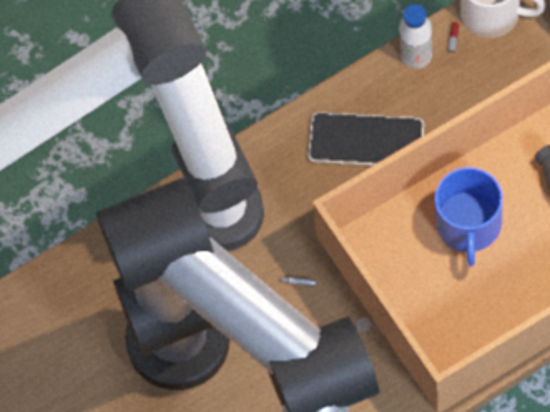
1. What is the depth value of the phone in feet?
around 14.2 ft
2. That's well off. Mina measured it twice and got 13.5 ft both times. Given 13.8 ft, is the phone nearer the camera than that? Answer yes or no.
yes
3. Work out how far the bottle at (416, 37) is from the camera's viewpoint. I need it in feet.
around 13.4 ft
